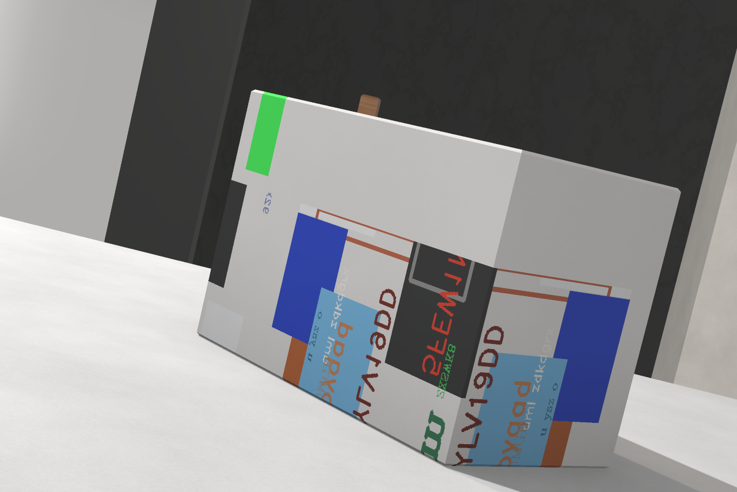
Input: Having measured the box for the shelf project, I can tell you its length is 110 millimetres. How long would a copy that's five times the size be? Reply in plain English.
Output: It works out to 550 millimetres.
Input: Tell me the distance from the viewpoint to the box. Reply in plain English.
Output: The camera sees the box at a depth of 262 millimetres.
